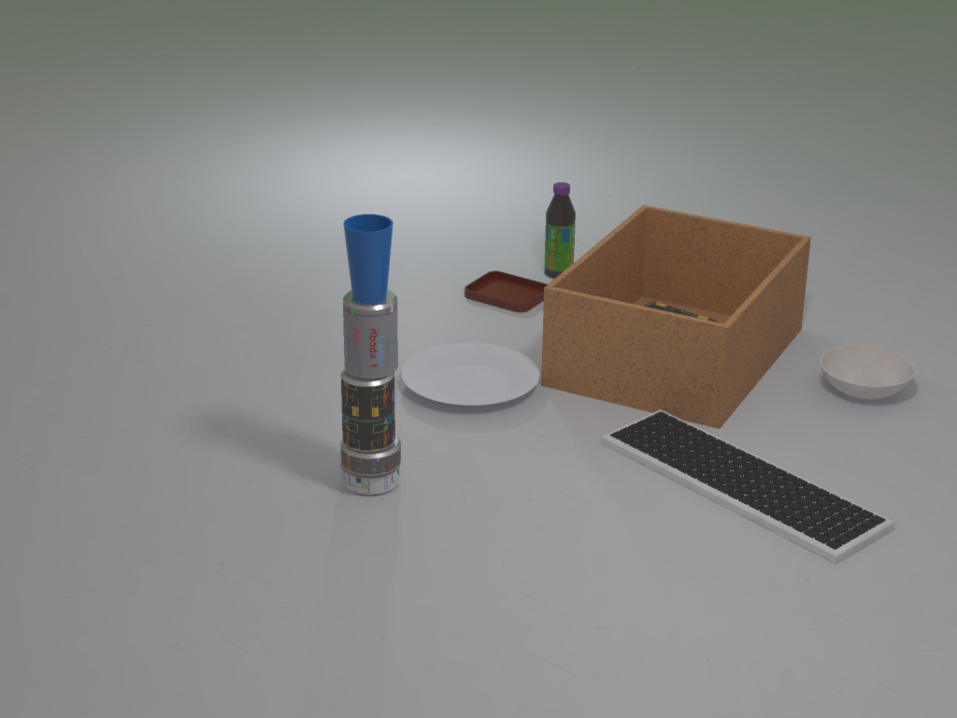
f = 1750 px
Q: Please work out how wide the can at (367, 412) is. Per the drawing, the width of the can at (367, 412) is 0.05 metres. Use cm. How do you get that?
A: Physical span = 5.0 cm (from the question)
No estimate is needed, so the answer is 5.0 cm.
